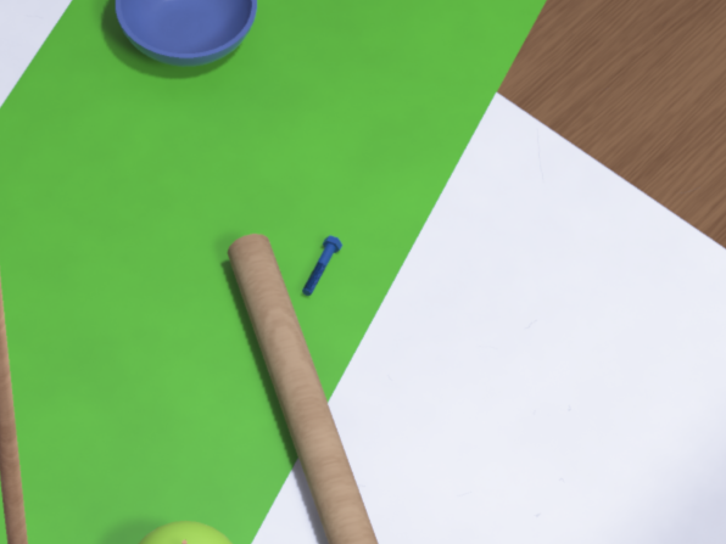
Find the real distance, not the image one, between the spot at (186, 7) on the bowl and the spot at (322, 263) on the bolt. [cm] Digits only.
21
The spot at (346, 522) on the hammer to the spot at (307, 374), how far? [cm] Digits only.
9
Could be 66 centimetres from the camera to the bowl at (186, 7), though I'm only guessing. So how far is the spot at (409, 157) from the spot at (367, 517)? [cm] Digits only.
26
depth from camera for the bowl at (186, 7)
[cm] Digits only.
175
